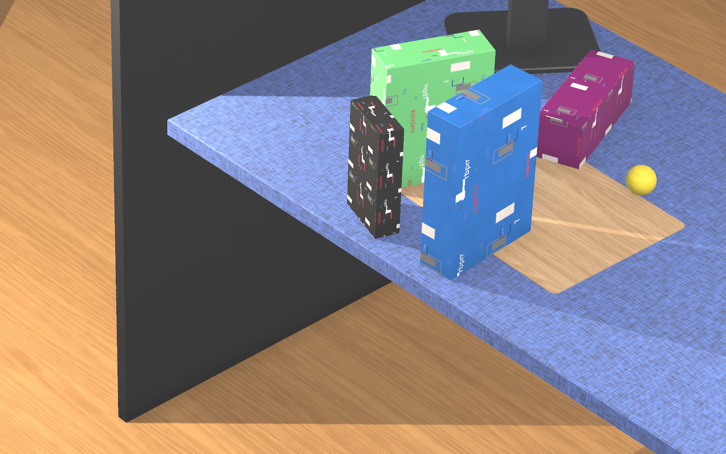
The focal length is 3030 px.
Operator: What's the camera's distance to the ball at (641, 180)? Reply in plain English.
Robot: 4.19 metres, roughly.
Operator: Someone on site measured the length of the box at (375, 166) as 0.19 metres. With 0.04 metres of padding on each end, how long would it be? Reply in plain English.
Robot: Going by the figure you gave, it's 0.27 metres.
